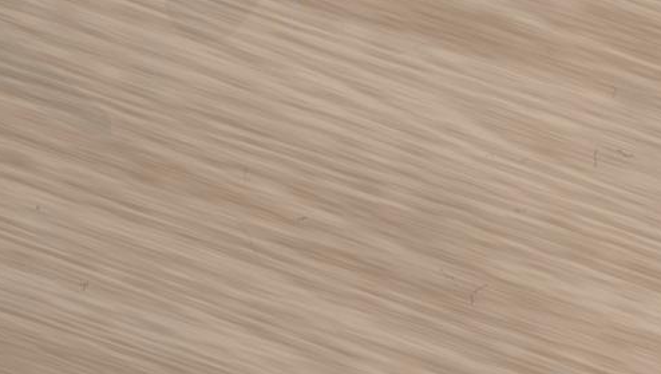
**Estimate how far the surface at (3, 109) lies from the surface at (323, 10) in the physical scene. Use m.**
0.089

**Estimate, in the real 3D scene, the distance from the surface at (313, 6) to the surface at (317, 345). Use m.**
0.089

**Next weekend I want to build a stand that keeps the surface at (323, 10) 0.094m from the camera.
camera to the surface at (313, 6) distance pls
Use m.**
0.206

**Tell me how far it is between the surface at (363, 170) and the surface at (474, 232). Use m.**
0.033

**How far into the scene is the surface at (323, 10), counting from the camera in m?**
0.206

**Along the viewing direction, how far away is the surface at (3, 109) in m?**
0.21

